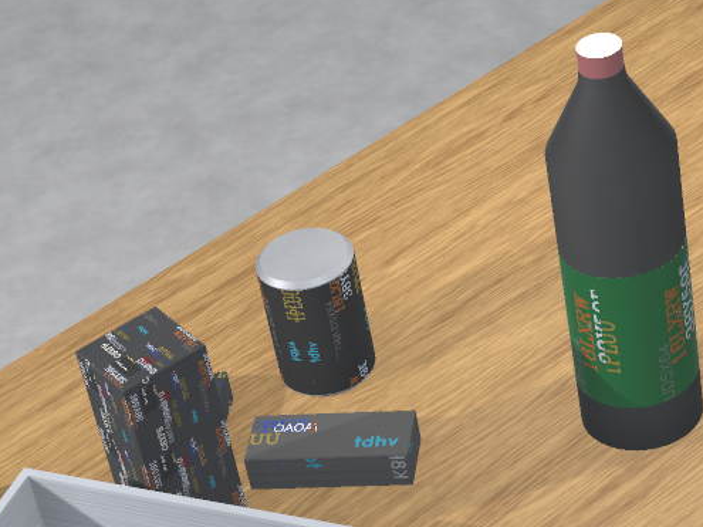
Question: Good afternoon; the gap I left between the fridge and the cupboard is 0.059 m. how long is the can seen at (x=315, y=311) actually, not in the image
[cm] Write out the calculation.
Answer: Depth ≈ 189.6 cm
Edge pixels: (298, 230), (334, 394)
Size in pixels = √((334 − 298)² + (394 − 230)²) = 168 px
Focal length ≈ 2530 px
True size = depth × size in pixels / focal length = 189.6 × 168 / 2530 = 12.6 cm
